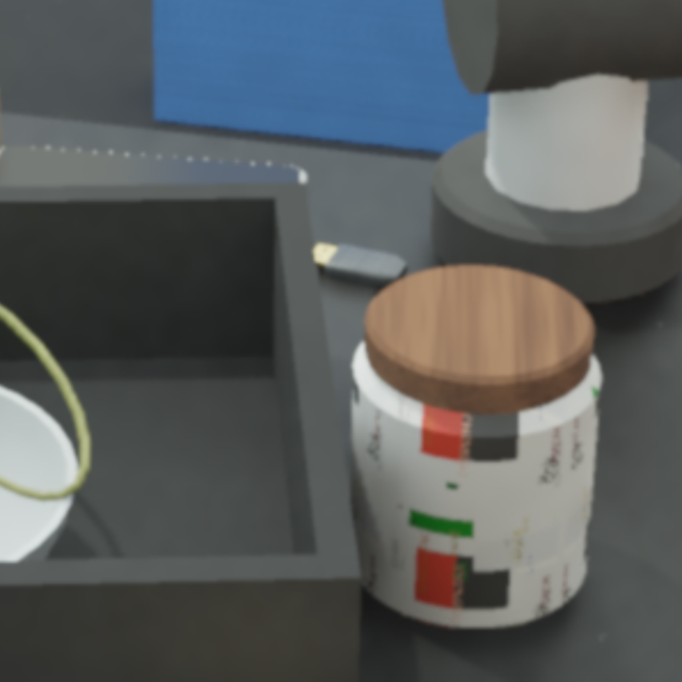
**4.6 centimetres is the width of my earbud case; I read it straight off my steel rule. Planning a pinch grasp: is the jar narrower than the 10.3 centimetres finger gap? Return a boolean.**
true

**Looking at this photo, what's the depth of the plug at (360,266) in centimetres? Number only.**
111.3

